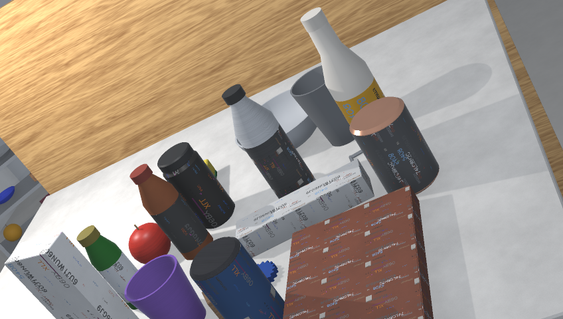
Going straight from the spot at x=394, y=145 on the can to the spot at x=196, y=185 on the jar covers 336 millimeters.
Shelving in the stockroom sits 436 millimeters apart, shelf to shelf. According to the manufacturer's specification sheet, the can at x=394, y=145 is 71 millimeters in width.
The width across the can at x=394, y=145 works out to 71 millimeters.
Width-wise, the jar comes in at 55 millimeters.
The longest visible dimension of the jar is 136 millimeters.
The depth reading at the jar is 1107 millimeters.
